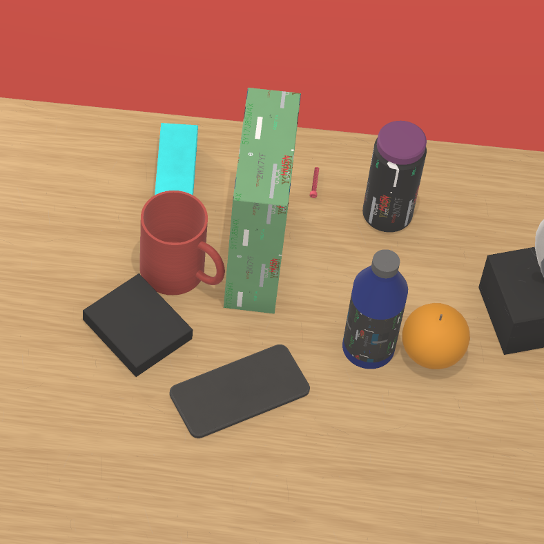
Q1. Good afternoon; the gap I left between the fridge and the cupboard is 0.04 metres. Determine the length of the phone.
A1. approximately 0.15 metres

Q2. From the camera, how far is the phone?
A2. approximately 2.29 metres

